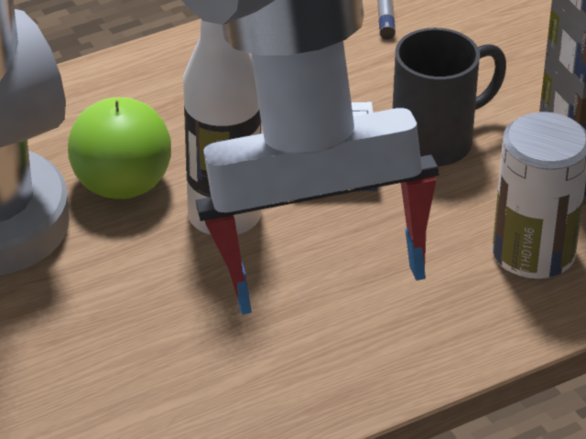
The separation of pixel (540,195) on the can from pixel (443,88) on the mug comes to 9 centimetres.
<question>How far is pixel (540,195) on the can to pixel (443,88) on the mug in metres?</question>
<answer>According to the information above, 0.09 metres.</answer>
